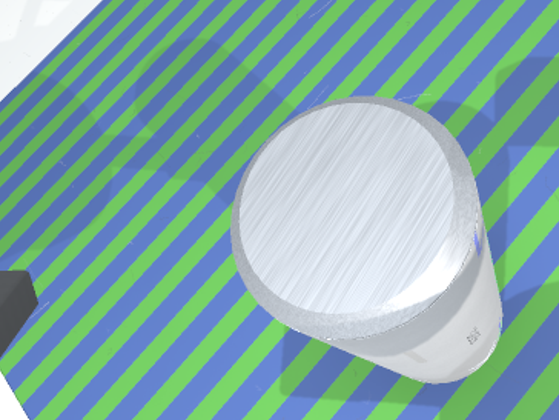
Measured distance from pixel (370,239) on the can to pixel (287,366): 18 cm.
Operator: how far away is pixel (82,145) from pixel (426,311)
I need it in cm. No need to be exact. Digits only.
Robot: 33
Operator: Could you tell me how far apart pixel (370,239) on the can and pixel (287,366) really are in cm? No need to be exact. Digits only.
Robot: 18
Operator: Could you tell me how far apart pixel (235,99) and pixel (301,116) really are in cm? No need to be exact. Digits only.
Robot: 22
